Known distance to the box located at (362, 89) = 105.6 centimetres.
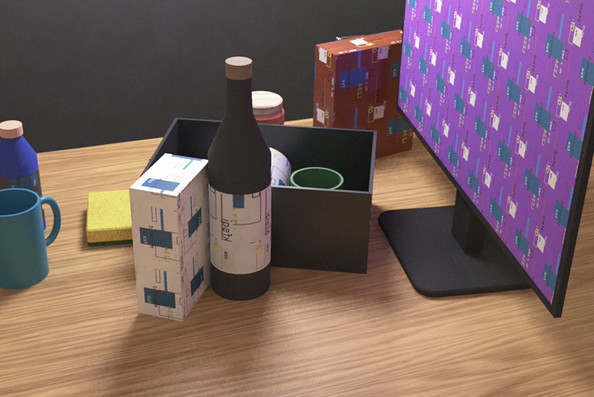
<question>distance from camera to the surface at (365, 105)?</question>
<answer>Seen from the camera, the surface at (365, 105) lies at a depth of 107 centimetres.</answer>
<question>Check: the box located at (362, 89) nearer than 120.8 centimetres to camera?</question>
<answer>yes</answer>
